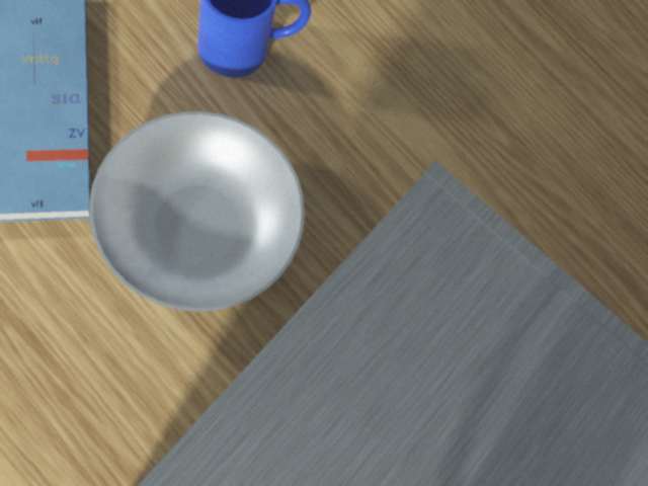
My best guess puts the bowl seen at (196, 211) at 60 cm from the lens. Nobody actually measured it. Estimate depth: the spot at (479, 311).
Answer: That's 54.1 cm.
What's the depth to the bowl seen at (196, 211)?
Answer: That's 81.8 cm.
